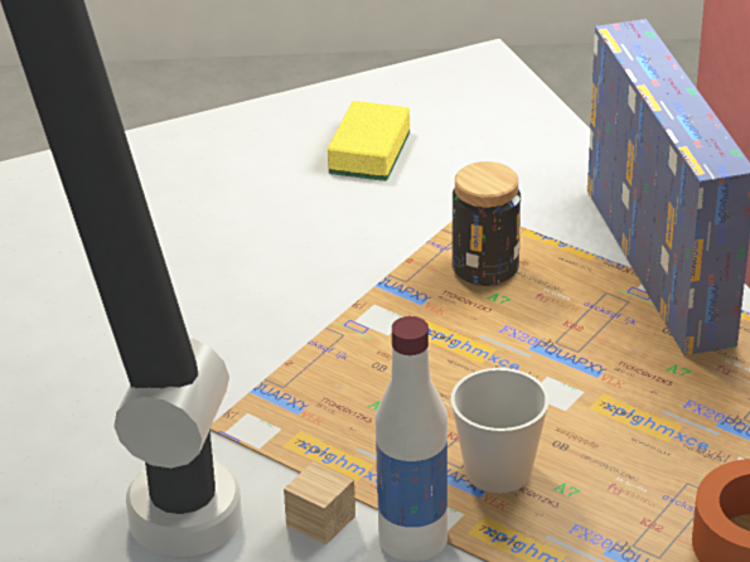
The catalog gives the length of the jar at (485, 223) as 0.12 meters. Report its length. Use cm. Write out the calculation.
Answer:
True size ≈ 12.0 cm, as given
There's nothing to calculate: the length is 12.0 cm.
